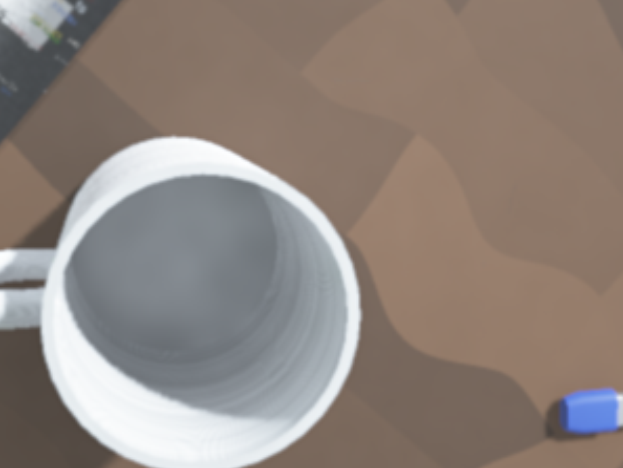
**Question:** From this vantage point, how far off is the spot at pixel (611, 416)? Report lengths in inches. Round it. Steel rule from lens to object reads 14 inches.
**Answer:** 14 inches

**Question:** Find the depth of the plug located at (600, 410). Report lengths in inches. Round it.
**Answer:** 14 inches

